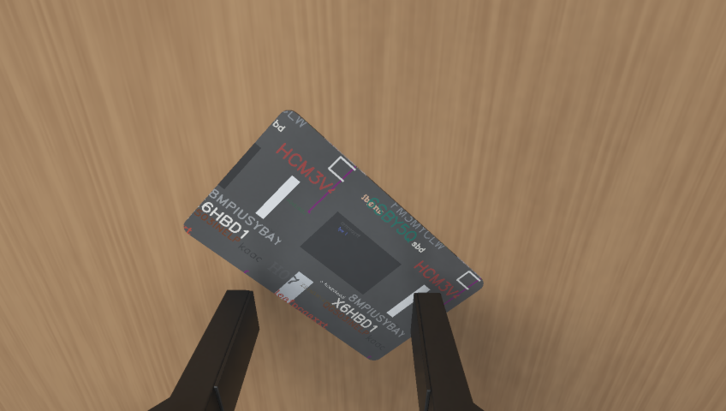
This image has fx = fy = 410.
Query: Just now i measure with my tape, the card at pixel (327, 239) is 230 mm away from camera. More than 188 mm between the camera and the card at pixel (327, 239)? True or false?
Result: True
